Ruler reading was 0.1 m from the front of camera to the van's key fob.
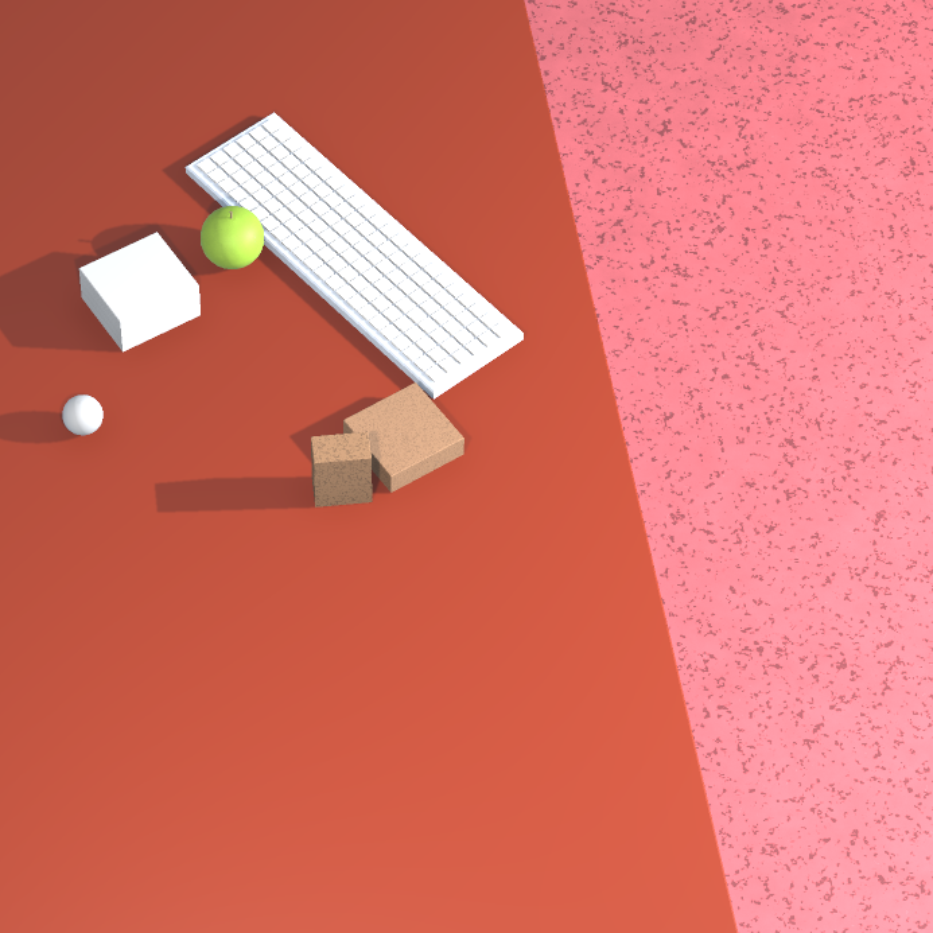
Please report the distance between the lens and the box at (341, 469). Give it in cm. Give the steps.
Physical size ≈ 6.1 cm
Endpoints: (313, 471), (370, 467)
Apparent size = √((370 - 313)² + (471 - 467)²) = 57 px
Focal length ≈ 4090 px
Distance = focal length · physical size / apparent size = 4090 · 6.1 / 57 = 437.7 cm
